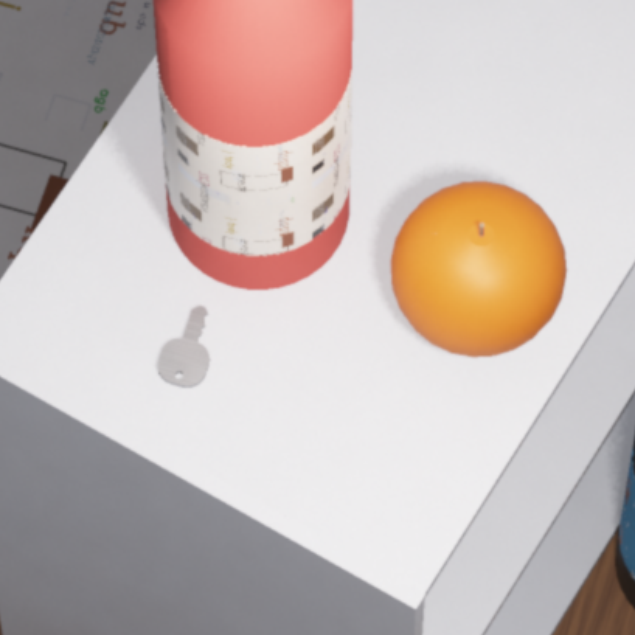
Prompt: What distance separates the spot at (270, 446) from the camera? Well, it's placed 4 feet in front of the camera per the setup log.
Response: It's 4 feet away.

